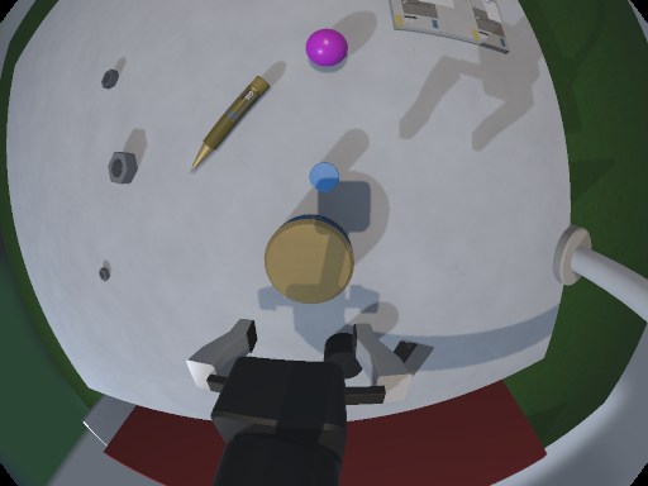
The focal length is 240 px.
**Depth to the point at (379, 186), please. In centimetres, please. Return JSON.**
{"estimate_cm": 23.2}

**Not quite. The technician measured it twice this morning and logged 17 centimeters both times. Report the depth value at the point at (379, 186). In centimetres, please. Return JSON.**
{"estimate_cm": 17}

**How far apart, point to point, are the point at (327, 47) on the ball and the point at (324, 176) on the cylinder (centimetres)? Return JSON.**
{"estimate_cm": 8.8}

